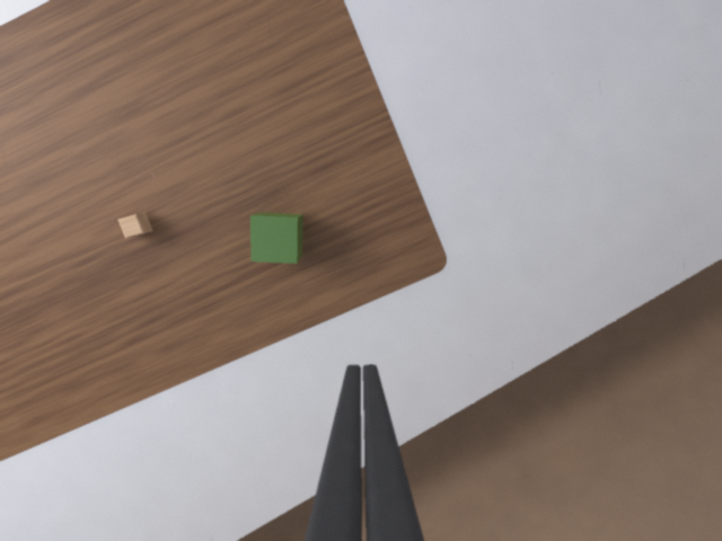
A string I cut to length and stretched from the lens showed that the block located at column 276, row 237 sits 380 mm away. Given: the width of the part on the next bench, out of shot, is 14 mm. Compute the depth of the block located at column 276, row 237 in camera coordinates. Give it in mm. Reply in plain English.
The block located at column 276, row 237 has a depth from the camera of 380 mm.
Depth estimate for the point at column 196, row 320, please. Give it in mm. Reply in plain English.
The distance from the camera to the point at column 196, row 320 is 442 mm.
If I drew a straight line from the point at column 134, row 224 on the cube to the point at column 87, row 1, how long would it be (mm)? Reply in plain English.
Between the point at column 134, row 224 on the cube and the point at column 87, row 1, the distance is 210 mm.
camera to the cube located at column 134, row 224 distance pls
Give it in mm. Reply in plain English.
Measured from the camera, the cube located at column 134, row 224 is 398 mm away.
